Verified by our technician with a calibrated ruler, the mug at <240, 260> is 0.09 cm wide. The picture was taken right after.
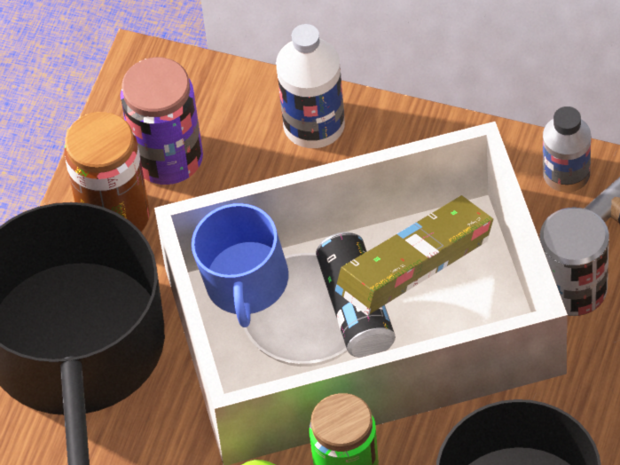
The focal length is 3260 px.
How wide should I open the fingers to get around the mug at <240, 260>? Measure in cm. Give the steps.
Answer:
0.09 cm can't be right, so I'll go by the picture.
Depth ≈ 343.6 cm
Opposite edges: (202, 278), (282, 249)
Size in pixels = √((282 − 202)² + (278 − 249)²) = 85 px
Actual size = depth × size in pixels / focal length = 343.6 × 85 / 3260 = 9.0 cm
